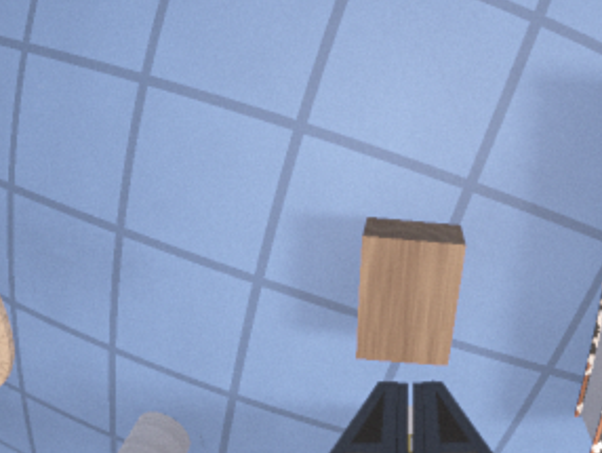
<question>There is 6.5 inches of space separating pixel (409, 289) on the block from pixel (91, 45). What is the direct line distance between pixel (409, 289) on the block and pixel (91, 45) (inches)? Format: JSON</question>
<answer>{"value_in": 6.5}</answer>
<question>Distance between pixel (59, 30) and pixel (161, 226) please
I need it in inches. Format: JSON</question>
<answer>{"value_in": 3.9}</answer>
